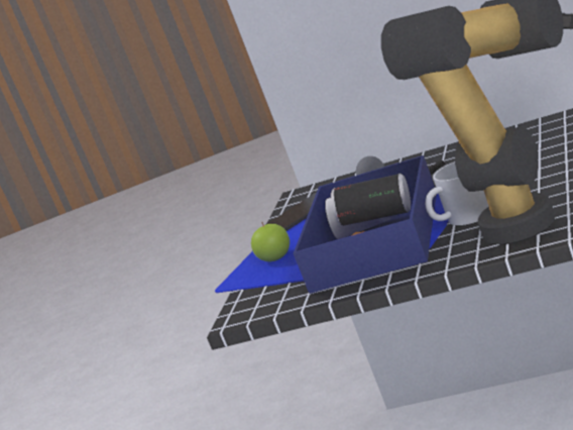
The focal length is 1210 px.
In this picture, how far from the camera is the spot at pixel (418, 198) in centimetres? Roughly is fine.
Its depth is about 199 cm.
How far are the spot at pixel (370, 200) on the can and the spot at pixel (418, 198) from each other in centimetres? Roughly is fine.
About 8 cm.
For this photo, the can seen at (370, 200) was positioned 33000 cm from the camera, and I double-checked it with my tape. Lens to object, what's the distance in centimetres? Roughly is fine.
About 201 cm, going by the photo. Is 33000 cm a typo?
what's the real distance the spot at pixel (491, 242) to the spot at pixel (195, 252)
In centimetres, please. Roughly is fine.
Roughly 270 cm in a straight line.
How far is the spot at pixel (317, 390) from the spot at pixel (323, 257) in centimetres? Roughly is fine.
About 123 cm, straight-line.
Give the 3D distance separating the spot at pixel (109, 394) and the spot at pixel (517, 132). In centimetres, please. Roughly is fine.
Roughly 206 cm.
